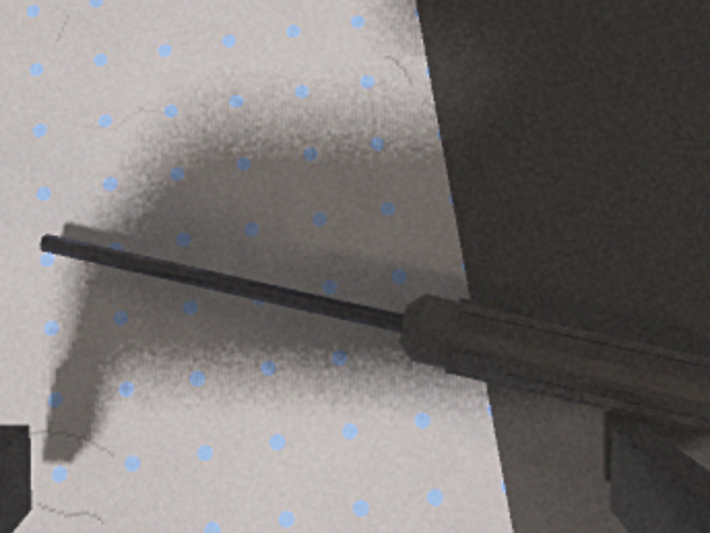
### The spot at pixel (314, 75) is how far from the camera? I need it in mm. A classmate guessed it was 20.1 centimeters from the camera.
182

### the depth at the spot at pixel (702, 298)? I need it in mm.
173

